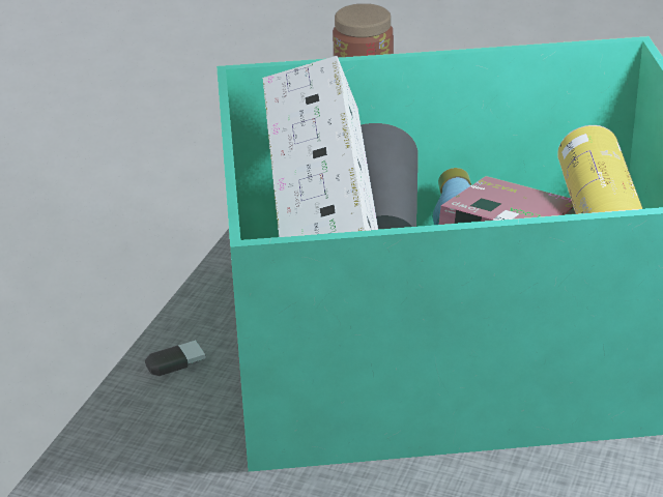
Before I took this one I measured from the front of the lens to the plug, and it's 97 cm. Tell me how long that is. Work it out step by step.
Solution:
Distance = 97.0 cm (your figure)
Endpoints: (147, 367), (202, 350)
Span in the image = √((202 − 147)² + (367 − 350)²) = 58 px
Focal length ≈ 1410 px
True span = distance × span in the image ÷ focal length = 97.0 × 58 ÷ 1410 = 4.0 cm
